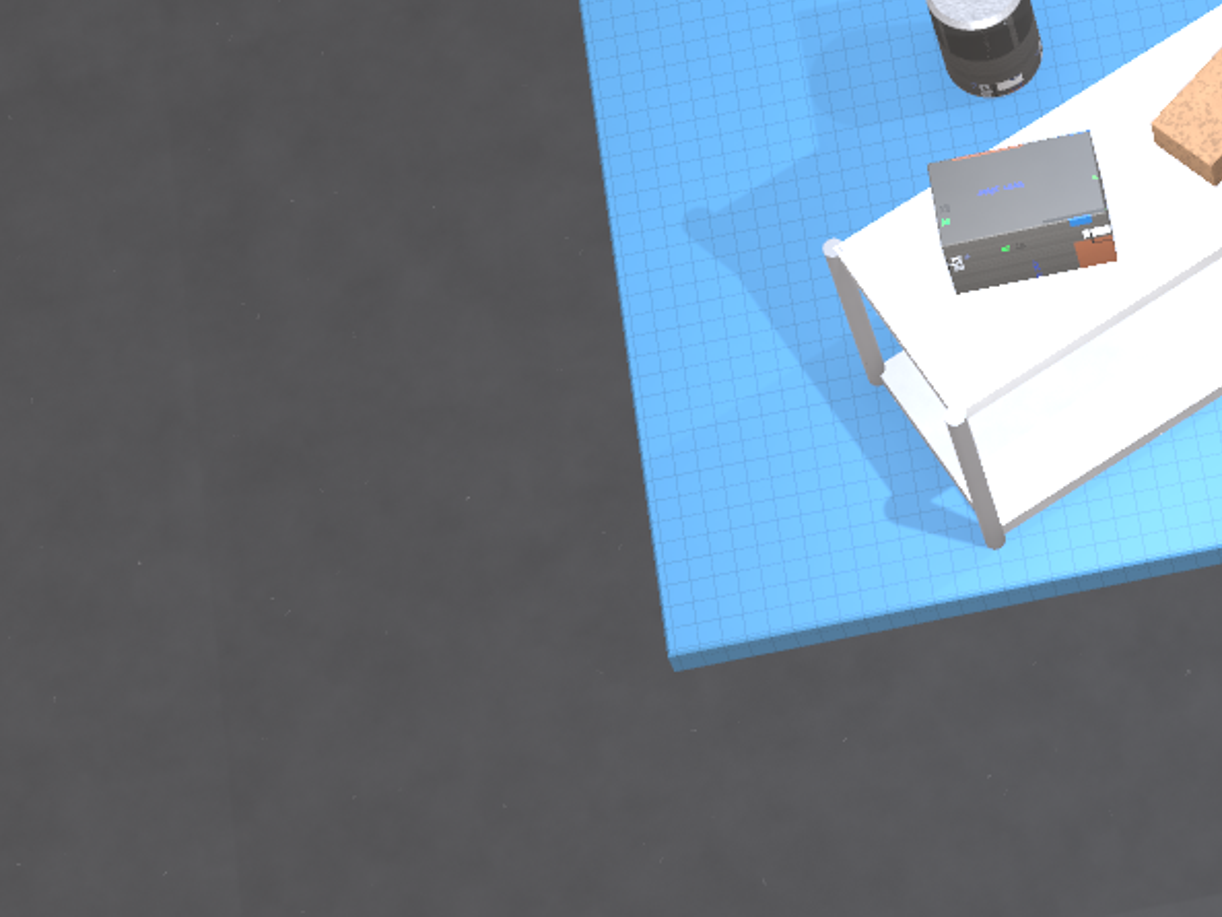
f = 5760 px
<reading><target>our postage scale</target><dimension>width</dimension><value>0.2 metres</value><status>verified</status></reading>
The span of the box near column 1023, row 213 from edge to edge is 0.1 metres.
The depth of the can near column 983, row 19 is 4.2 metres.
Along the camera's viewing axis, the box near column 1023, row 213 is 3.9 metres out.
